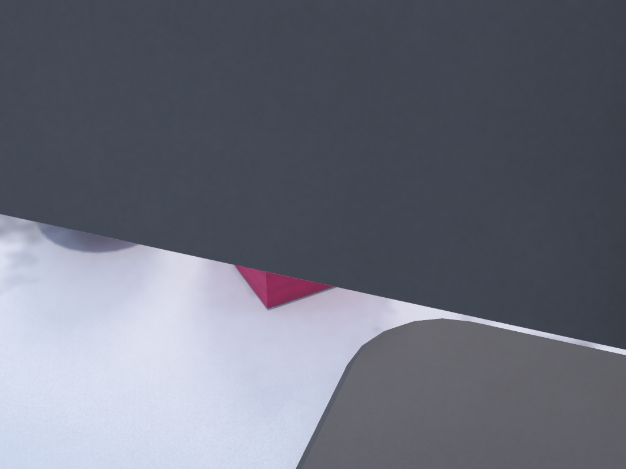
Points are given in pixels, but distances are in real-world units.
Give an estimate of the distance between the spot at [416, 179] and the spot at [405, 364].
127mm

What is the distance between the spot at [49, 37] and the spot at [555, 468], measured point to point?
159mm

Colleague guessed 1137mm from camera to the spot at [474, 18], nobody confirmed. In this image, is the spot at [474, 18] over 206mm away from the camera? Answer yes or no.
Yes

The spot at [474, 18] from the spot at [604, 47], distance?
21mm

